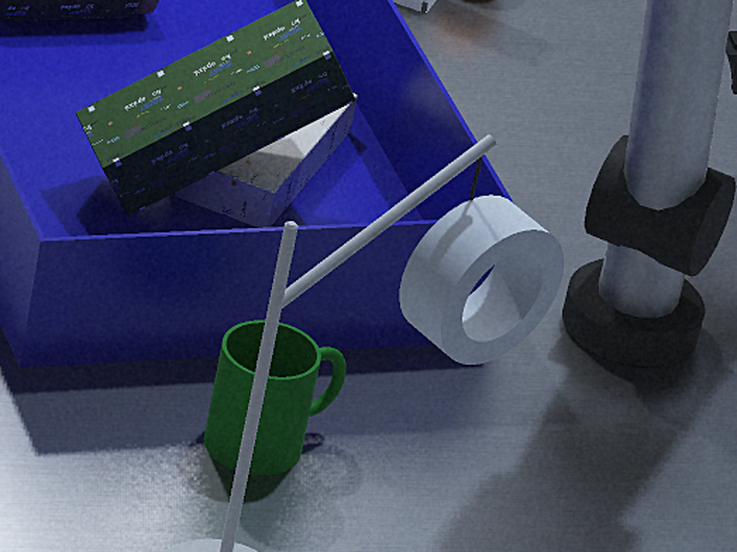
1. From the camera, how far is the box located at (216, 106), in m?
3.94 m
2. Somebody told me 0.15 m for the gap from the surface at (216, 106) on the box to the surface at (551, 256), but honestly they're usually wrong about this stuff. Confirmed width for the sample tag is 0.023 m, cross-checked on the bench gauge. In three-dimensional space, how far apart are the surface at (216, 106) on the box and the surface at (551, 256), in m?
0.47 m
